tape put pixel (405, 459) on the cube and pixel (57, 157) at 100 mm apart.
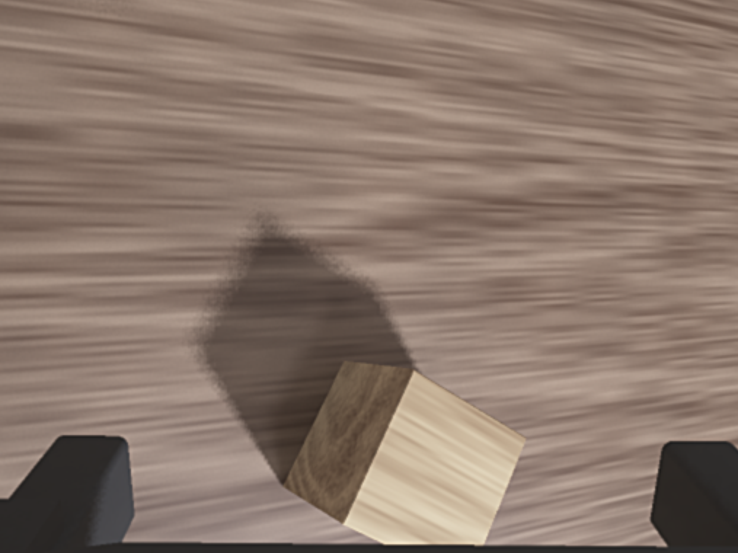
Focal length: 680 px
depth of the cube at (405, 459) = 144 mm
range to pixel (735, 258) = 252 mm
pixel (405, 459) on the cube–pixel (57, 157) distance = 100 mm
